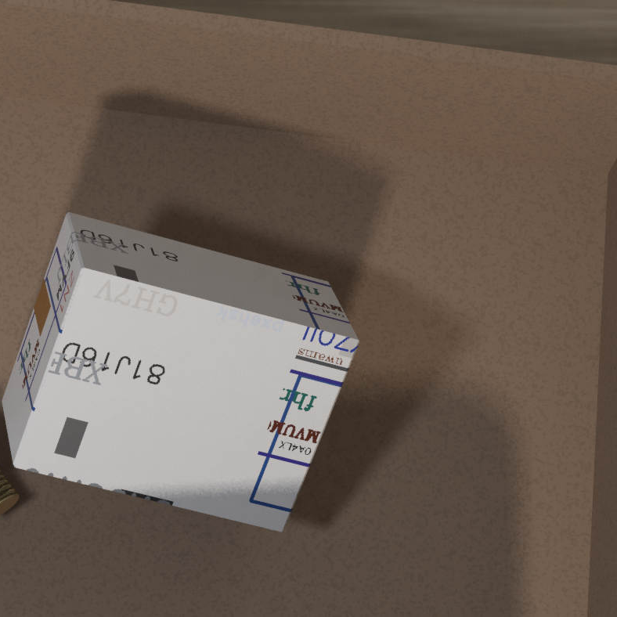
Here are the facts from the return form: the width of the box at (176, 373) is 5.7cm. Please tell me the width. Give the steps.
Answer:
True size = 5.7 cm (as stated)
So the width is 5.7 cm.
